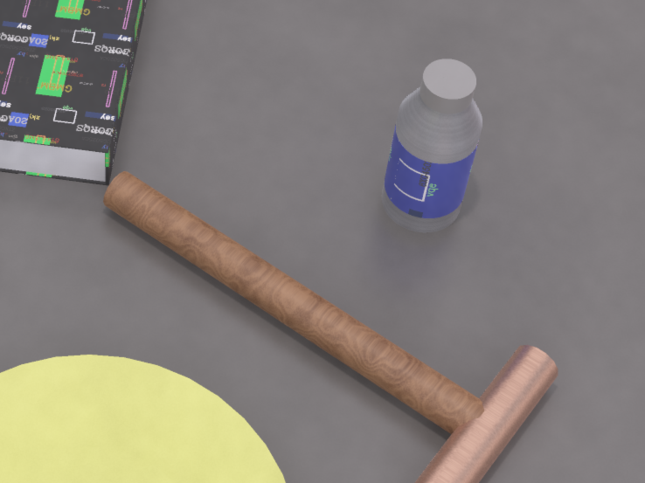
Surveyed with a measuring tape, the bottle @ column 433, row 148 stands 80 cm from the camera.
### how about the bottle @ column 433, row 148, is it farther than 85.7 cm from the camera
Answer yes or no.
no

